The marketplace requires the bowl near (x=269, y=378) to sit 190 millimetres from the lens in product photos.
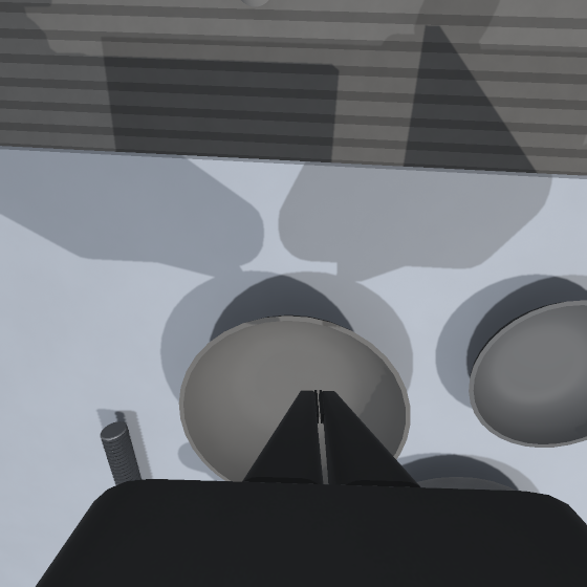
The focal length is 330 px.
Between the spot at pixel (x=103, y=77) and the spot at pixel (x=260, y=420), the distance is 904 millimetres.
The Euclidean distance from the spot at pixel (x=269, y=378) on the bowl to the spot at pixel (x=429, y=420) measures 129 millimetres.
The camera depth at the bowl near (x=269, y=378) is 247 millimetres.
